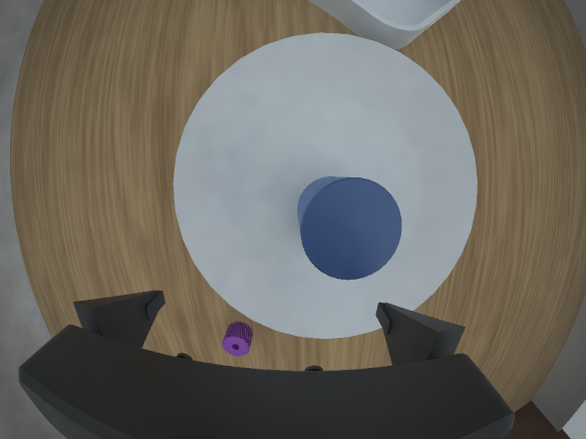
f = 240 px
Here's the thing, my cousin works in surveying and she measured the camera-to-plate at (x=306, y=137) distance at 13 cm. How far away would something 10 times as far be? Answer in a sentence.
It works out to 130 cm.
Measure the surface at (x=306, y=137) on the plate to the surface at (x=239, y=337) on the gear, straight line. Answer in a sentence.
I get 12.8 cm.
